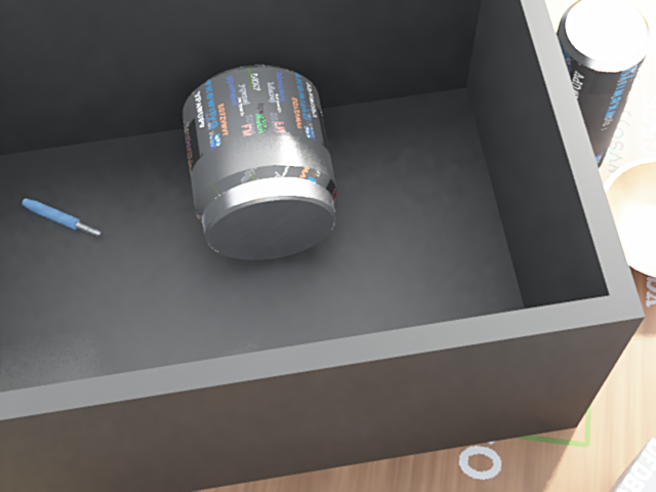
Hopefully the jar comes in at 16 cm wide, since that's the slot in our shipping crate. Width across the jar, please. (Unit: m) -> 0.085m.
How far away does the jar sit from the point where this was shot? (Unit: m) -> 0.666m.
